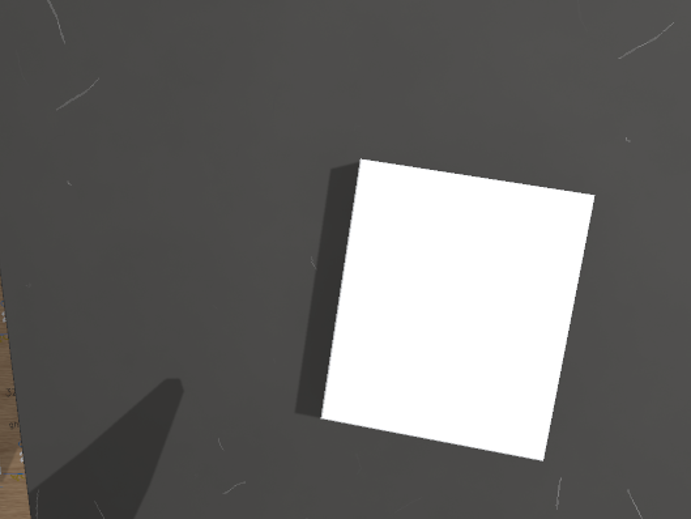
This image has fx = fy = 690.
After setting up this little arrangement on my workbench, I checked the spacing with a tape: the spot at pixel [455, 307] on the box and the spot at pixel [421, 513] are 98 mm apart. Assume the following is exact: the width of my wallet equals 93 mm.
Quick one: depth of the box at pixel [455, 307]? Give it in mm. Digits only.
261

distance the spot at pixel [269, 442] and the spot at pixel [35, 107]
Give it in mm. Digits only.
175

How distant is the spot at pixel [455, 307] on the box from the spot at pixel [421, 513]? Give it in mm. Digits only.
98

